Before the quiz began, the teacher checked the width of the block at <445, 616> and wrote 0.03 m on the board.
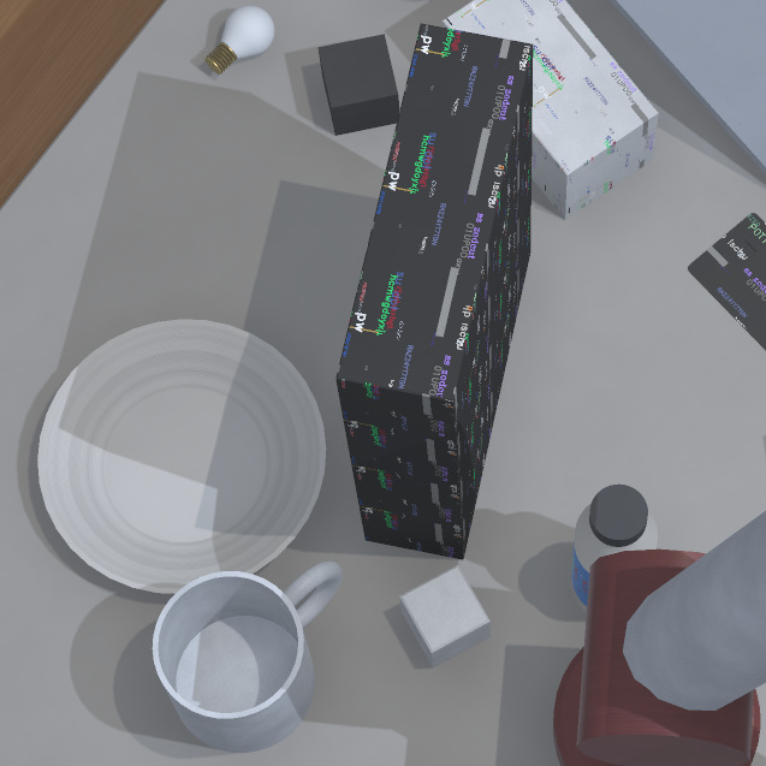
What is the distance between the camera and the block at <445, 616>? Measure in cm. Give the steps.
Actual size ≈ 3.0 cm (as stated)
Edge pixels: (413, 633), (476, 598)
Apparent size = √((476 − 413)² + (633 − 598)²) = 72 px
Focal length ≈ 2860 px
Distance from the camera = focal length × actual size ÷ apparent size = 2860 × 3.0 ÷ 72 = 119.2 cm
